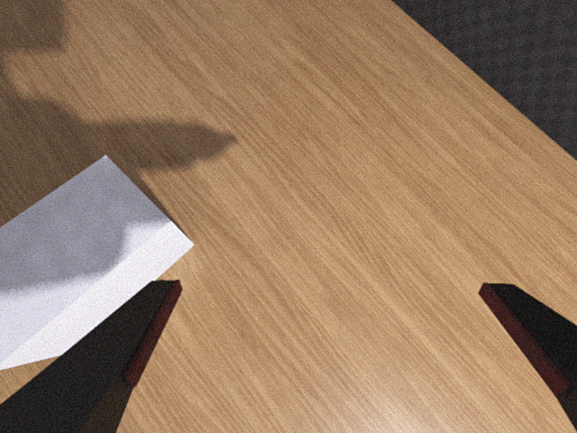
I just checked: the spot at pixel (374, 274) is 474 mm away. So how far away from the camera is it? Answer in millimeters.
474
